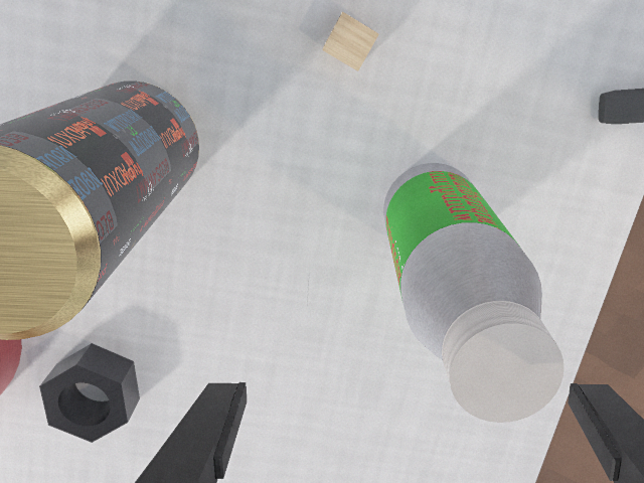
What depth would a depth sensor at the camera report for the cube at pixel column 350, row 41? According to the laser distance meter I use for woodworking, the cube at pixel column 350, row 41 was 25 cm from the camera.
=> 25 cm
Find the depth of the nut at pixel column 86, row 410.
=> 32.3 cm
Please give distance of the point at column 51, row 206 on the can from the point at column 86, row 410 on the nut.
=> 19.9 cm
